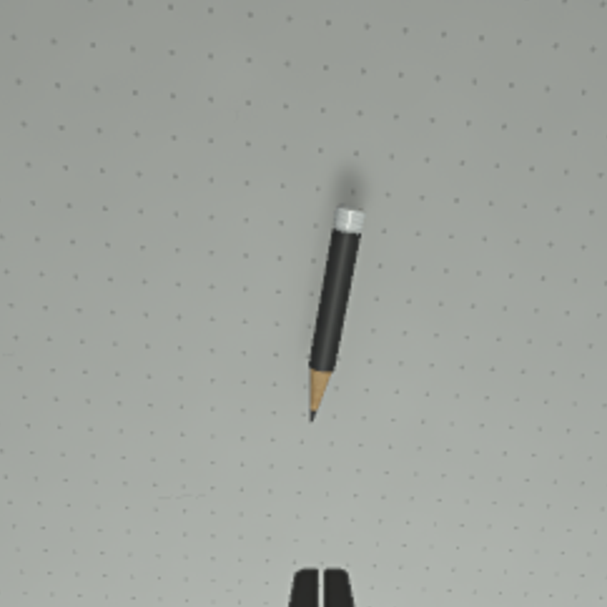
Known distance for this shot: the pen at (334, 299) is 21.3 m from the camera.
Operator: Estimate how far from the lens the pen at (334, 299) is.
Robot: 21.3 m can't be right. It looks like about 21.3 centimeters.
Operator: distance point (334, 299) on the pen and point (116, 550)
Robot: 15.6 centimeters.
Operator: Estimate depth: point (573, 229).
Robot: 21.6 centimeters.
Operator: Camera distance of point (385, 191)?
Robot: 21.6 centimeters.
